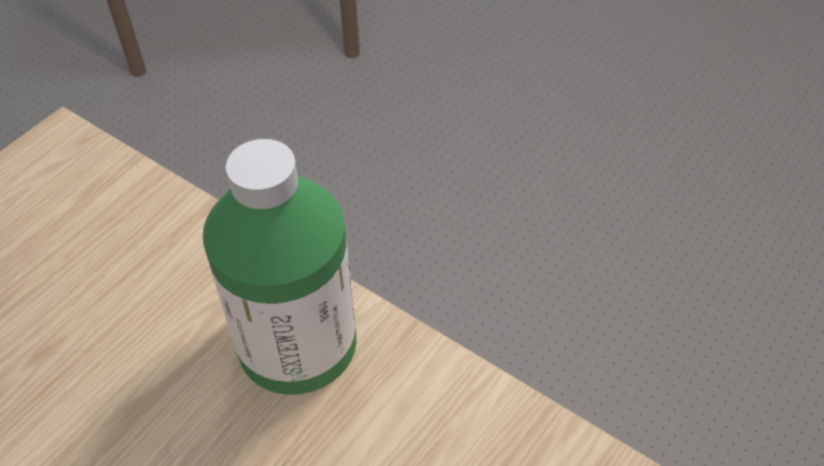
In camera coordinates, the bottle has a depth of 410 mm.
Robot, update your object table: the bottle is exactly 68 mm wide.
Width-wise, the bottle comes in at 68 mm.
